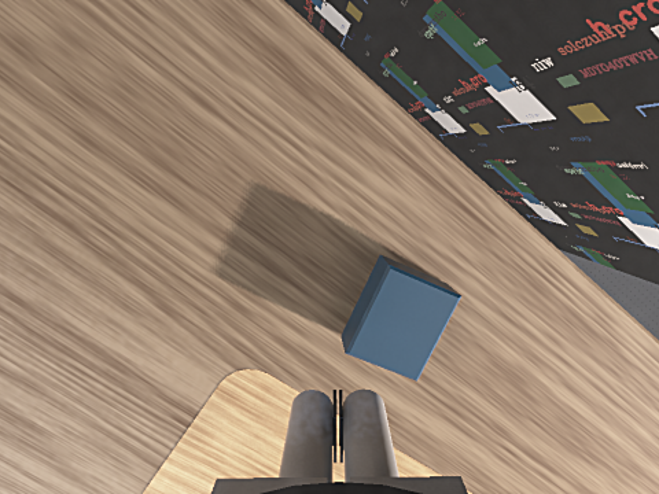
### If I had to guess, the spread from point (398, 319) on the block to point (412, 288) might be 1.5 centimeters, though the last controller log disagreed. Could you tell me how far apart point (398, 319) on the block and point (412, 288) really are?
1.4 centimeters

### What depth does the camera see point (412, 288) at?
17.2 centimeters

